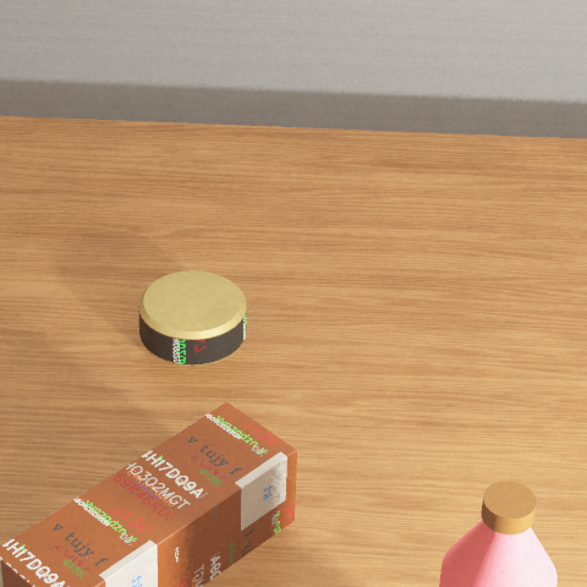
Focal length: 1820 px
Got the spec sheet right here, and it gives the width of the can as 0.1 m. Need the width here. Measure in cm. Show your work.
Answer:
True size = 10.0 cm, as given
No estimate is needed, so the answer is 10.0 cm.
